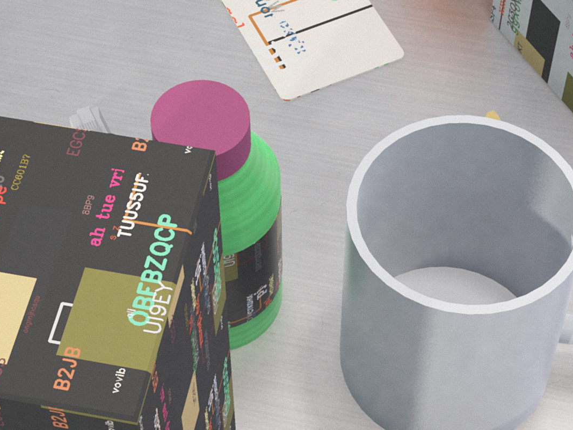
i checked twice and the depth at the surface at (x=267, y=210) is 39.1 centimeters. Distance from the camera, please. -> You said it's 39.1 centimeters.
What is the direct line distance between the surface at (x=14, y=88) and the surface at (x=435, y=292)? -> It comes to 15.3 centimeters.
